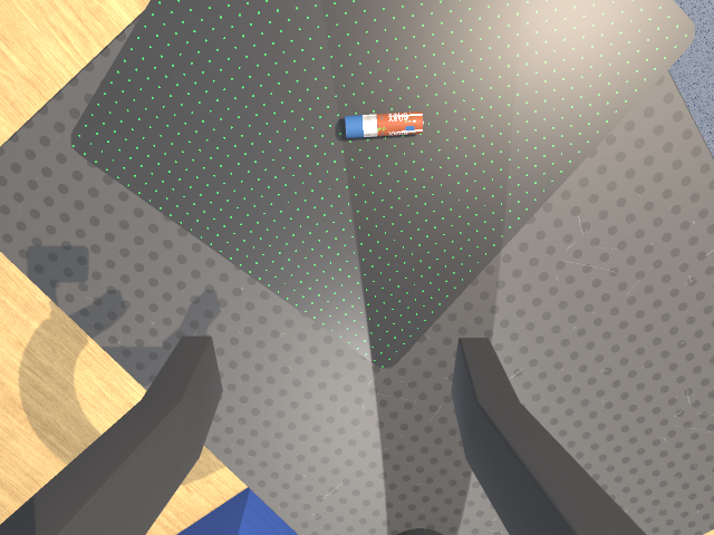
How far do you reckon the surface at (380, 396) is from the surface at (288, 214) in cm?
21.3 cm
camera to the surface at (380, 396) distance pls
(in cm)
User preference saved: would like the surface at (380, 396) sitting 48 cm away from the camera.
48.7 cm
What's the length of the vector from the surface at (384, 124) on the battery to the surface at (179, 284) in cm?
24.4 cm
